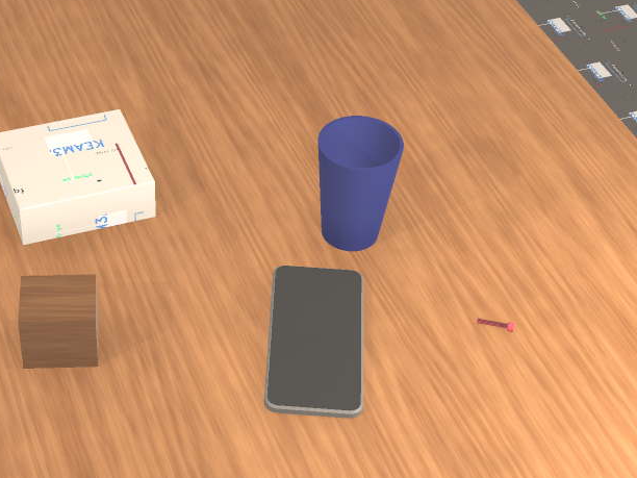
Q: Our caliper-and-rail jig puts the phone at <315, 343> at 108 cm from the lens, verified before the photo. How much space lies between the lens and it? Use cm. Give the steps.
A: Distance from the camera: about 108.0 cm, as given
There's nothing to calculate: the depth is 108.0 cm.
